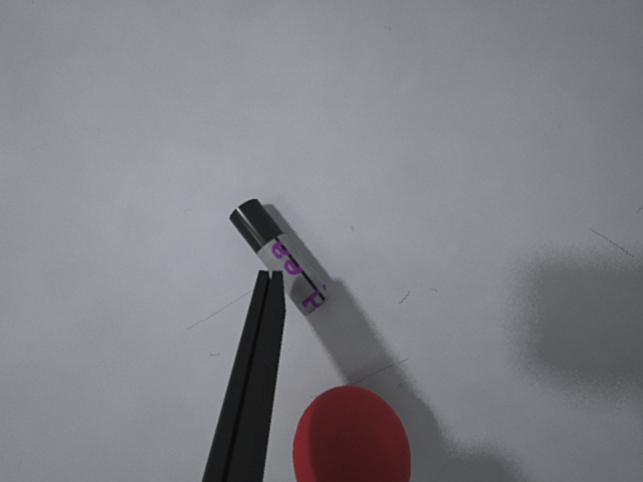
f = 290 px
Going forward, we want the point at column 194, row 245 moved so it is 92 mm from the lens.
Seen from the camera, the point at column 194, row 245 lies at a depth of 128 mm.
